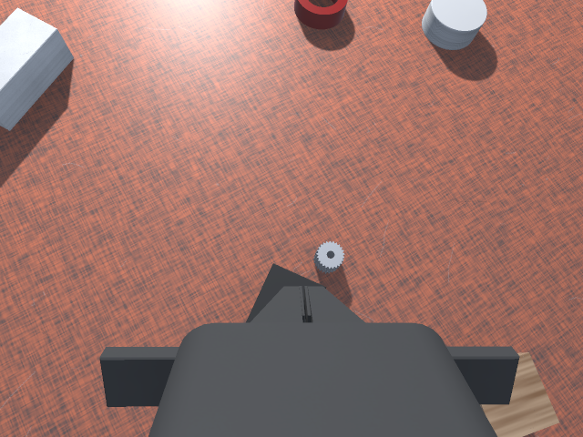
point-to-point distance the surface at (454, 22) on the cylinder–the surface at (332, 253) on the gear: 24 cm
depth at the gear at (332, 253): 35 cm
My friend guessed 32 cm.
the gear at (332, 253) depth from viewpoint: 35 cm
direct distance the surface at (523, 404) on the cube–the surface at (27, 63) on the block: 43 cm
